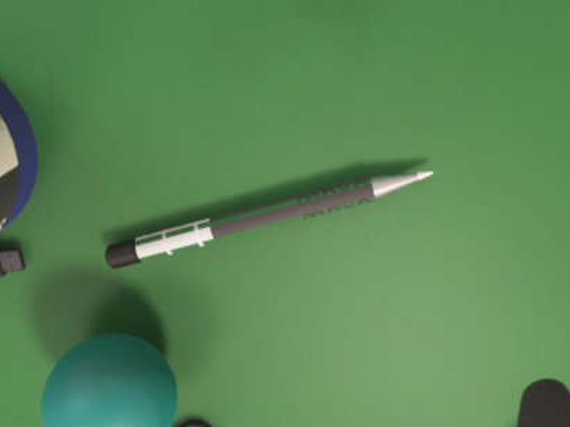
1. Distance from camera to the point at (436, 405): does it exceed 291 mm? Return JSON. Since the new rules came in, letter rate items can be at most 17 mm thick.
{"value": false}
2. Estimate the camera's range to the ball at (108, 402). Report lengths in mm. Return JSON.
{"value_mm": 180}
